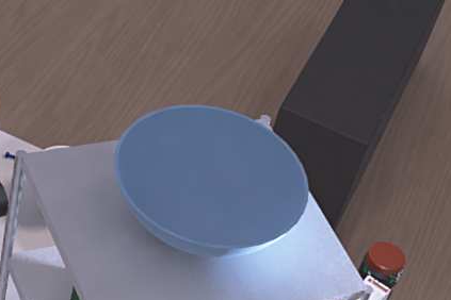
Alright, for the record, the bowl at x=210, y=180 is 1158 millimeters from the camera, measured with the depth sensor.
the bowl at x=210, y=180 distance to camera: 1158 millimeters.
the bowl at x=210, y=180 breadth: 161 millimeters.
